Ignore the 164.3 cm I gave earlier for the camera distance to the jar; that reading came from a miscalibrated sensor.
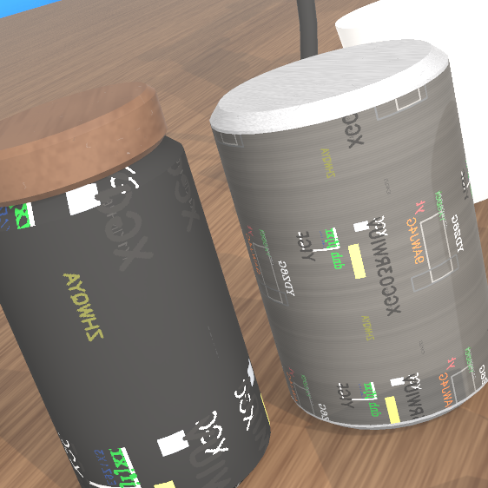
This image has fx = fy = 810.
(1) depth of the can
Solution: 23 cm
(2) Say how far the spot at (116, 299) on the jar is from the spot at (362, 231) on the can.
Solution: 7.2 cm
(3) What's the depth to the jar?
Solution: 21.8 cm
